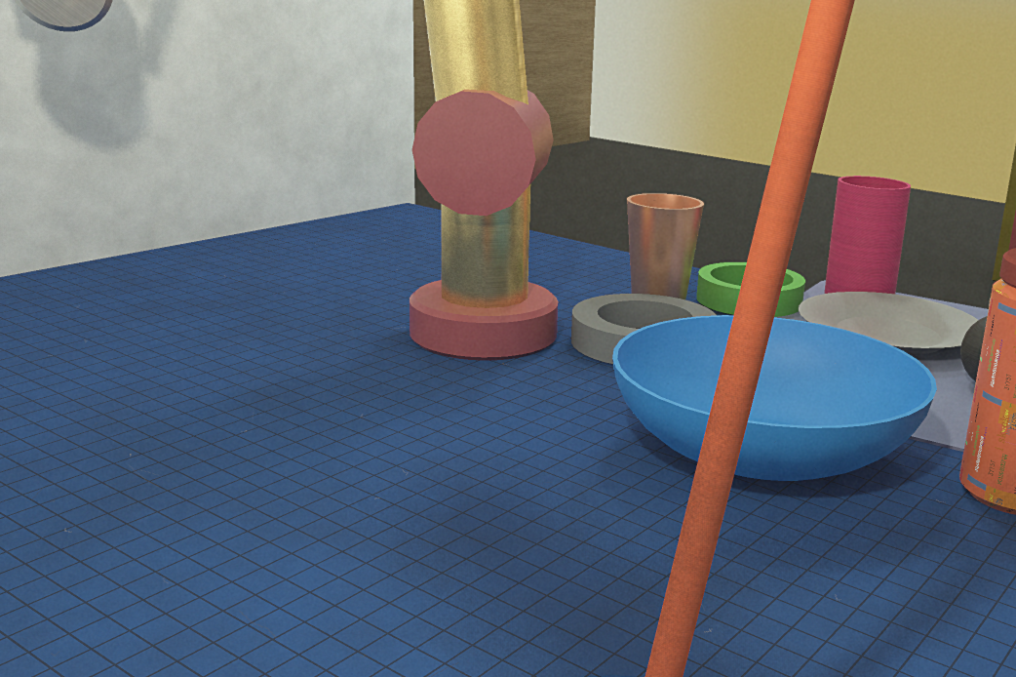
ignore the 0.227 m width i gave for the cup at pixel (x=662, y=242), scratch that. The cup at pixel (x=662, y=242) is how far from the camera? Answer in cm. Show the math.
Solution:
True size ≈ 5.7 cm
Endpoints: (629, 241), (695, 248)
Size in pixels = √((695 − 629)² + (248 − 241)²) = 66 px
Focal length ≈ 1080 px
Distance = focal length × true size ÷ size in pixels = 1080 × 5.7 ÷ 66 = 93.3 cm
